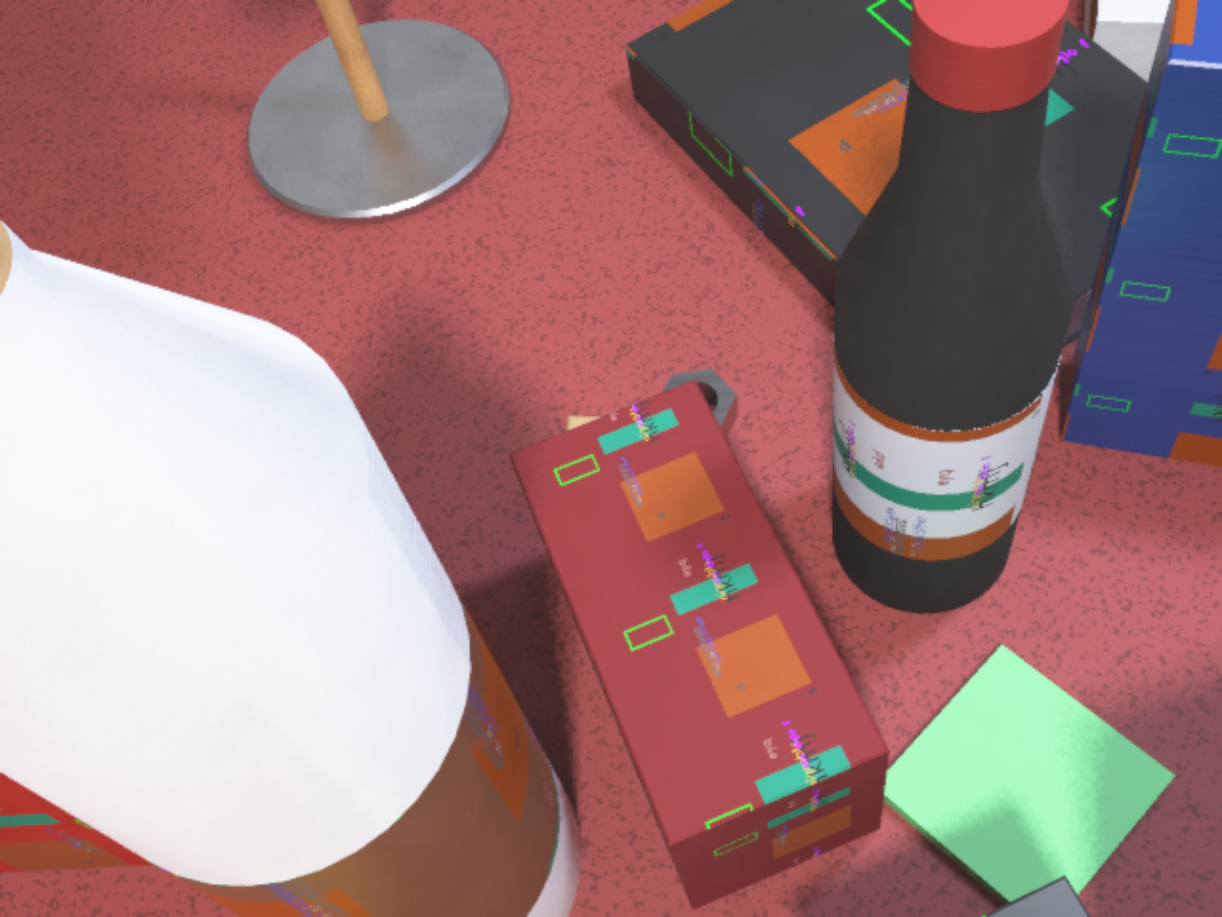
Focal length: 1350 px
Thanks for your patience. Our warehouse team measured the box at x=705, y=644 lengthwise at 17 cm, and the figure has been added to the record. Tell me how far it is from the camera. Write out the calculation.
Physical span = 17.0 cm, as given
Edge pixels: (618, 409), (803, 860)
Span in the image = √((803 - 618)² + (860 - 409)²) = 487 px
Distance from the camera = focal length × physical span / span in the image = 1350 × 17.0 / 487 = 47.1 cm
